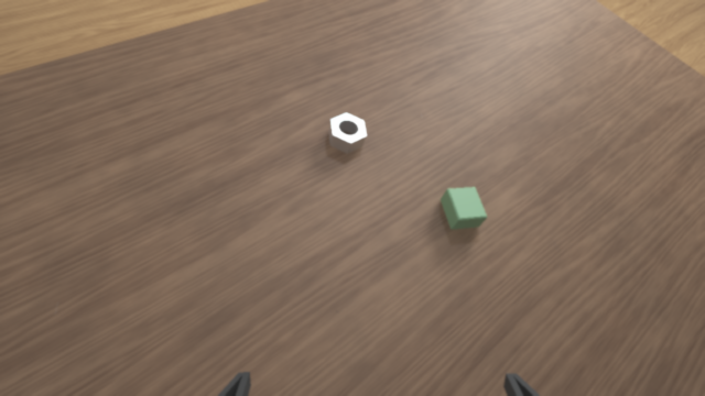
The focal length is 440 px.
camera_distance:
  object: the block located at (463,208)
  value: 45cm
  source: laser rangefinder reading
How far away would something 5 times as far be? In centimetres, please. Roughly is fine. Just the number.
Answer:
225
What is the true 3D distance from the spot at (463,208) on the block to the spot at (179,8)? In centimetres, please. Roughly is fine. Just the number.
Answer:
177
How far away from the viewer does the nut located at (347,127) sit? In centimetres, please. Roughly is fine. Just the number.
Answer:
50
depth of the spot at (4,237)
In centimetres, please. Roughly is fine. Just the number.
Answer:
37
